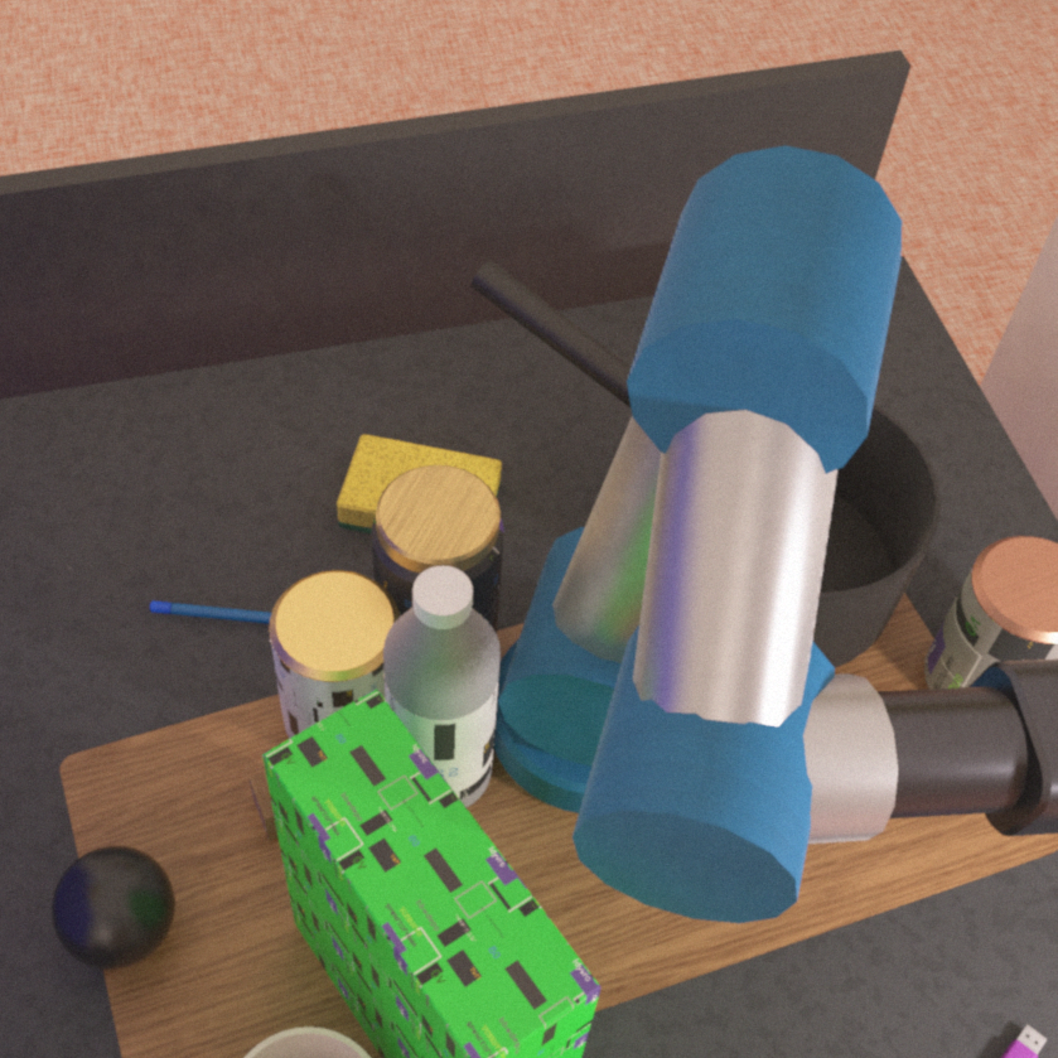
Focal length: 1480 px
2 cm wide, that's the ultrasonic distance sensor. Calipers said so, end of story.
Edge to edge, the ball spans 6 cm.
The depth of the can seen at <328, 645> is 82 cm.
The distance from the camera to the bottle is 77 cm.
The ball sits 78 cm from the camera.
